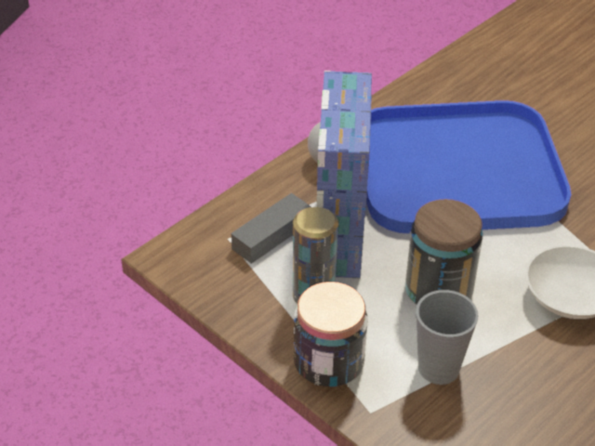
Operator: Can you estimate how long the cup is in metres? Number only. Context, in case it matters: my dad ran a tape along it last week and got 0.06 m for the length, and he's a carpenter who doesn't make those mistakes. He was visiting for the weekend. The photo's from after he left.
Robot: 0.06
